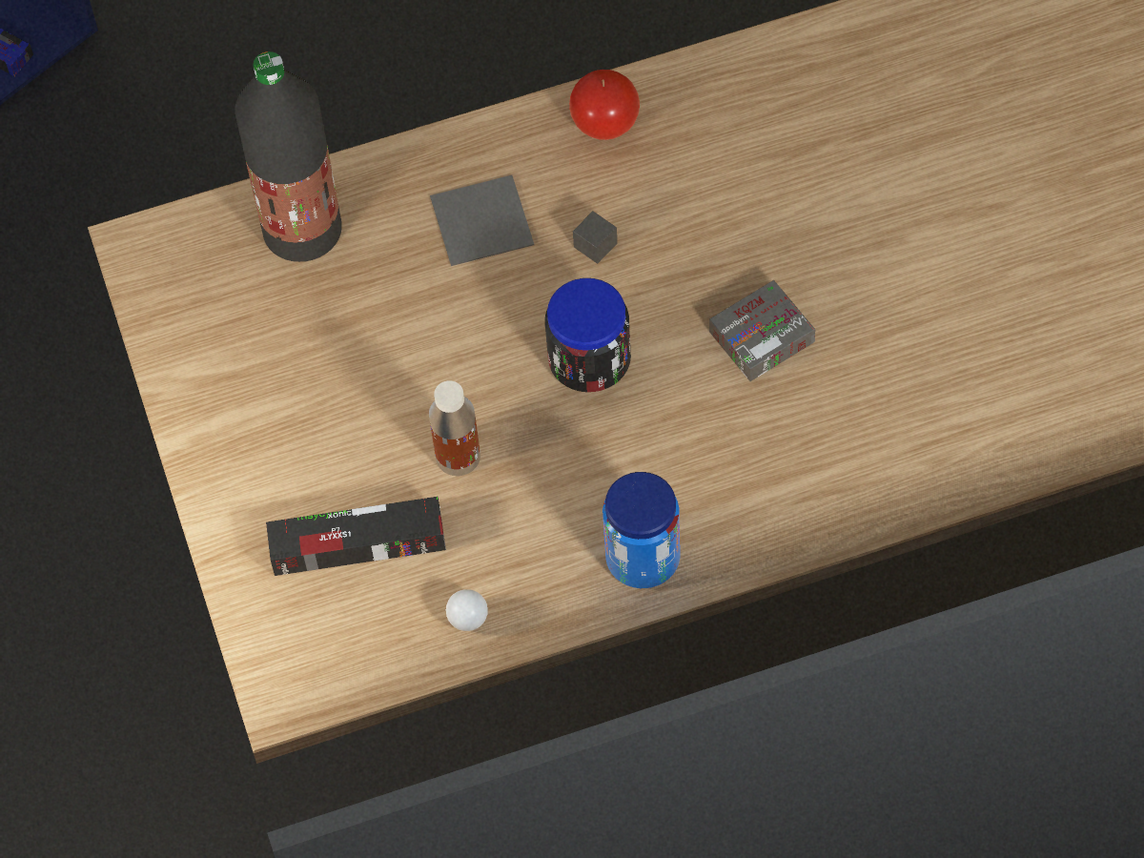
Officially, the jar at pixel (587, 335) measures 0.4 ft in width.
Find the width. 0.4 ft
